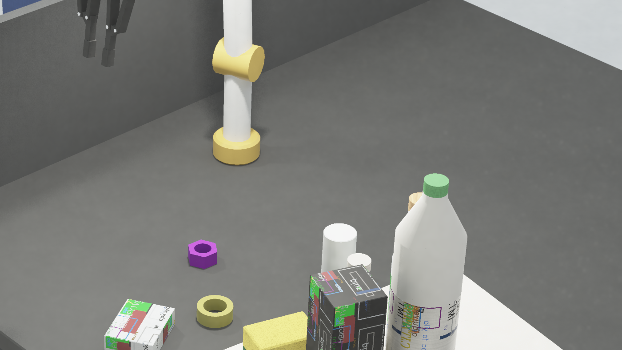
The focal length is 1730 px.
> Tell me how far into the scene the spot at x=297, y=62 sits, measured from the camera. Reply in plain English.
The range from the camera to the spot at x=297, y=62 is 2.96 meters.
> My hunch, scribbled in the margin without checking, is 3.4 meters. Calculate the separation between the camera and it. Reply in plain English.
The camera sees the spot at x=297, y=62 at a depth of 2.96 meters.
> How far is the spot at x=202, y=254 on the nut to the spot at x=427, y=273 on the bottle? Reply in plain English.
Measured in 3D, the distance from the spot at x=202, y=254 on the nut to the spot at x=427, y=273 on the bottle is 0.45 meters.
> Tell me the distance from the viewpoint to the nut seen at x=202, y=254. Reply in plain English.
The camera is separated from the nut seen at x=202, y=254 by 2.42 meters.
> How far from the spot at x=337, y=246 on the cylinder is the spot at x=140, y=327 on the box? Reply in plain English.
Measured in 3D, the distance from the spot at x=140, y=327 on the box to the spot at x=337, y=246 on the cylinder is 0.3 meters.
